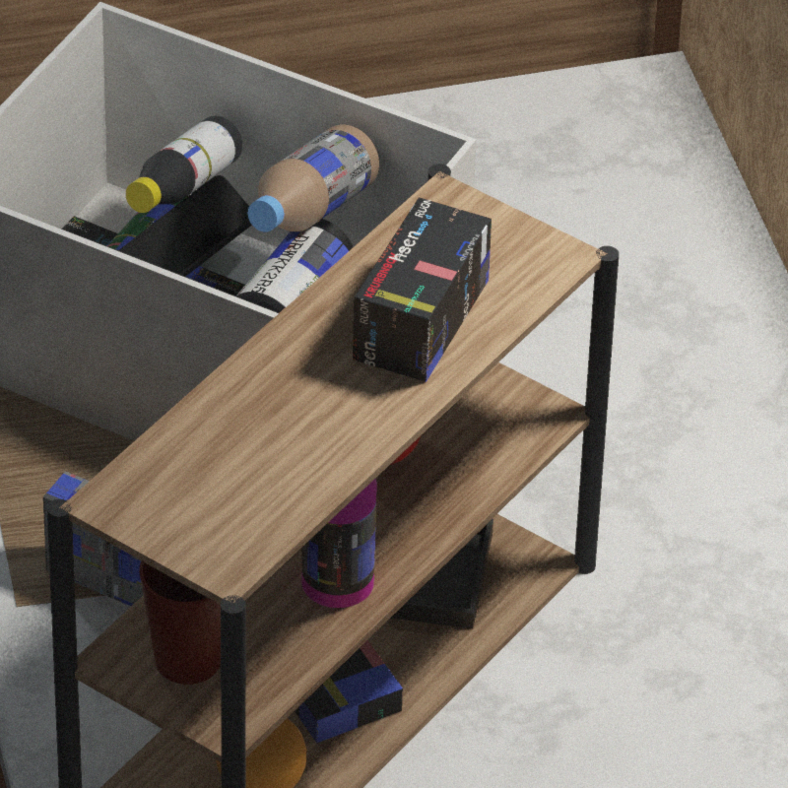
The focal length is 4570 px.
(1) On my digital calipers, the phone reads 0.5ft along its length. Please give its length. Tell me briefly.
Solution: The overall length of the phone works out to 0.5ft.
